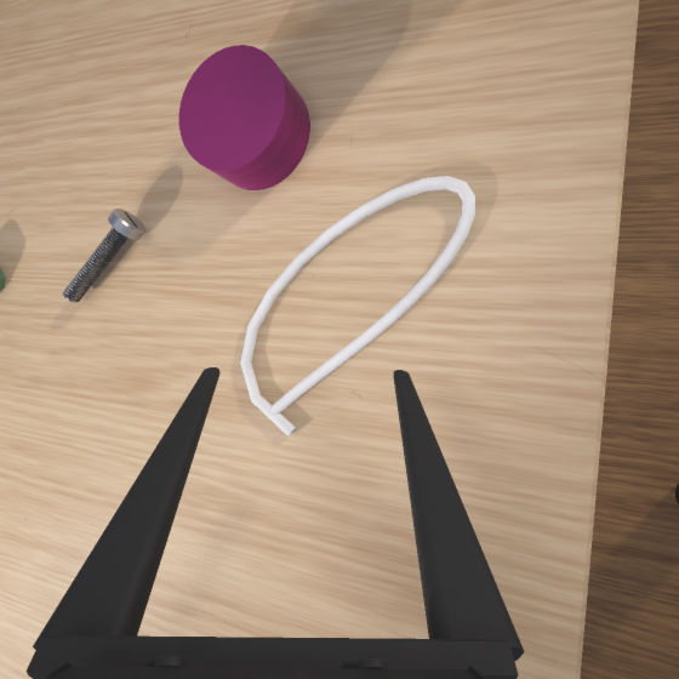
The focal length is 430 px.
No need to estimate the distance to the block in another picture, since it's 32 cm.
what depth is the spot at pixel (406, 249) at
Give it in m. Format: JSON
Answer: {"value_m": 0.197}
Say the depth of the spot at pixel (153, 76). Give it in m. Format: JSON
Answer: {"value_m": 0.247}
